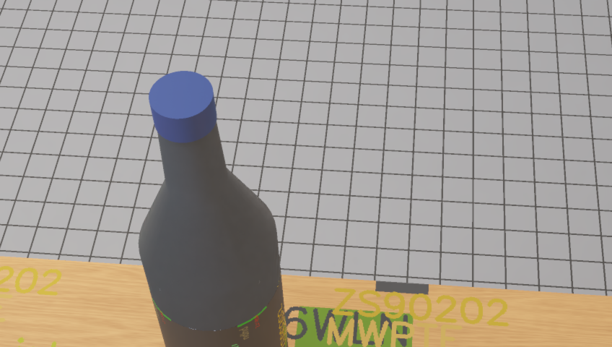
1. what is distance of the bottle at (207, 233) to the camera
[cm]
53.8cm.
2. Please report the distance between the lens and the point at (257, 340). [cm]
60.9cm.
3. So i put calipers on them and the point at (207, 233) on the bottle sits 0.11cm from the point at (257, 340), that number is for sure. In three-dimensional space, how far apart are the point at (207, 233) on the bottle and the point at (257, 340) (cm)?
It looks closer to 9.9cm, so I'd double-check that 0.11cm.
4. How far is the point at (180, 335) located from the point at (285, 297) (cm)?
18.2cm.
